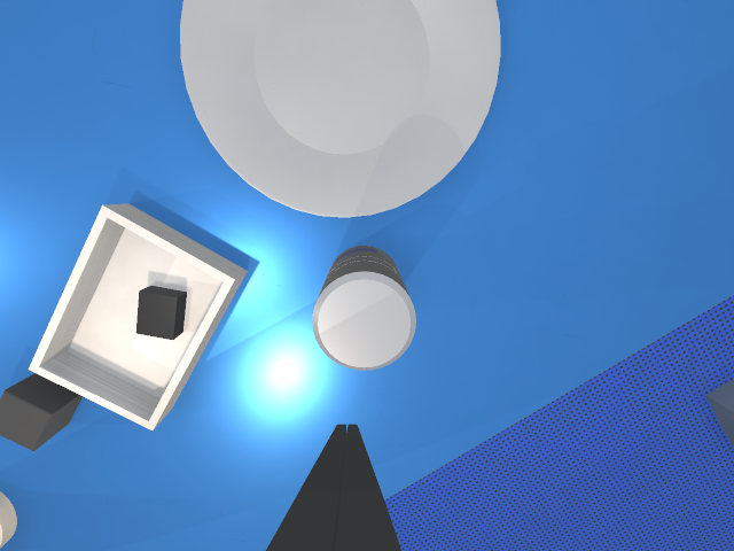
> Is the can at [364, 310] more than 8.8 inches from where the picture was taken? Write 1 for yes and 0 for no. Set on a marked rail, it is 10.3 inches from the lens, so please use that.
1
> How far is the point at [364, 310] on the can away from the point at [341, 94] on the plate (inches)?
Straight line: 8.3 inches.
